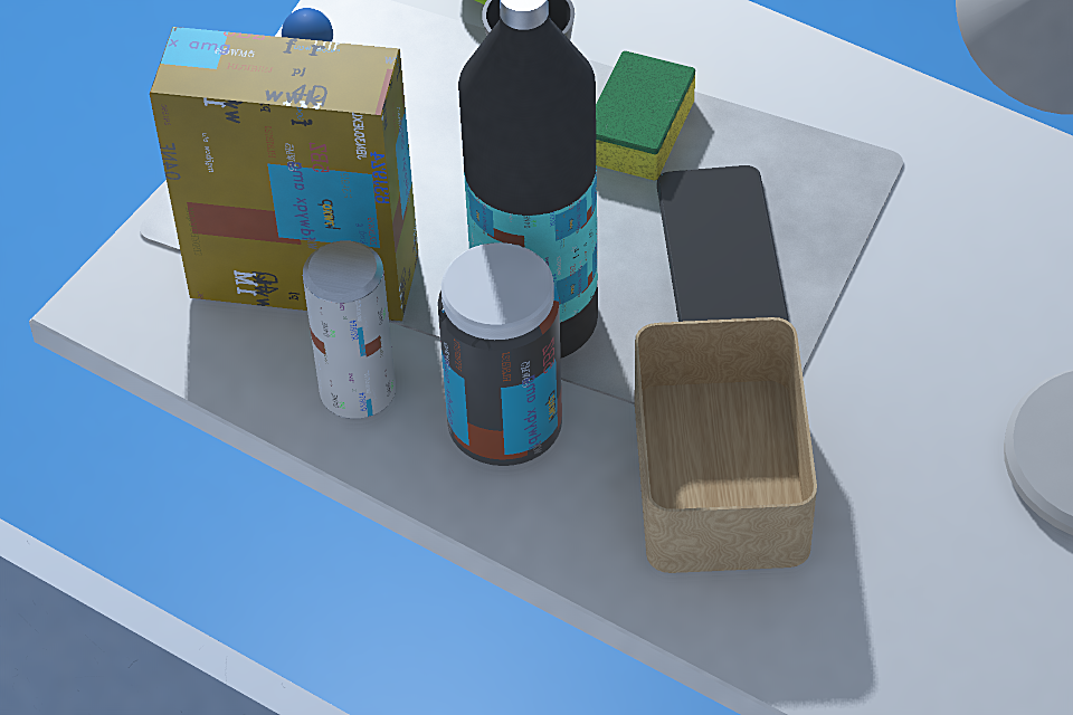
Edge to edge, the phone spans 0.08 metres.
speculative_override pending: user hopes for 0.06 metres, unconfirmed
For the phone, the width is 0.08 metres.
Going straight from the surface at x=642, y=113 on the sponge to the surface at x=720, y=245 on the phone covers 0.12 metres.
